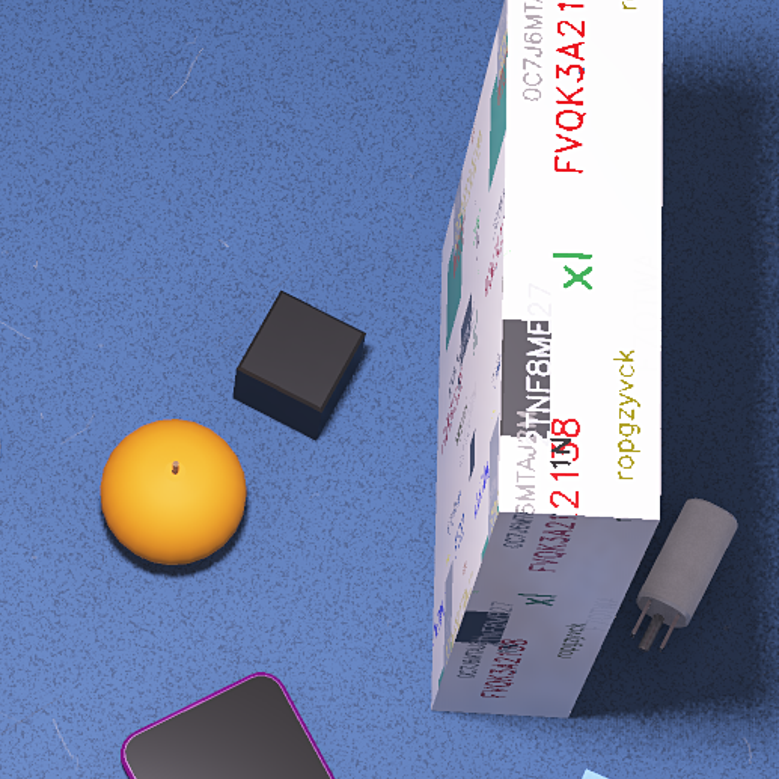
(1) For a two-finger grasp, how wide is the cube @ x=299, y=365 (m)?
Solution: 0.04 m.
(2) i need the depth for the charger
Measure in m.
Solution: 1.71 m.
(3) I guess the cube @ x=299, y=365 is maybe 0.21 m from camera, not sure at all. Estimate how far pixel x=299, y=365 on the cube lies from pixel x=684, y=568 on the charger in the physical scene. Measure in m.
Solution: 0.18 m.
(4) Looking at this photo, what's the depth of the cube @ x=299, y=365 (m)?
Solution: 1.73 m.
